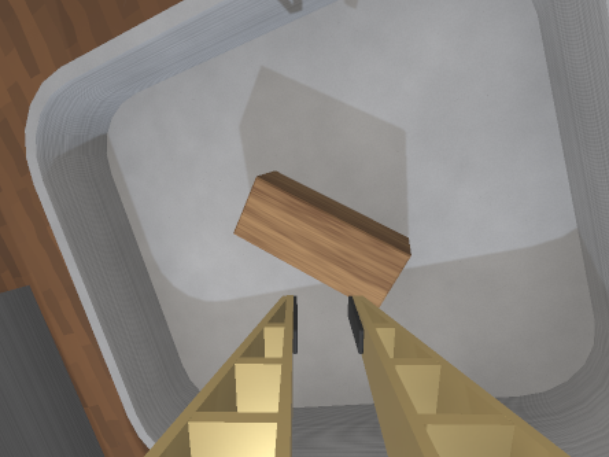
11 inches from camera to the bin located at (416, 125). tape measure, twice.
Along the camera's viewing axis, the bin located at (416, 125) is 11 inches out.
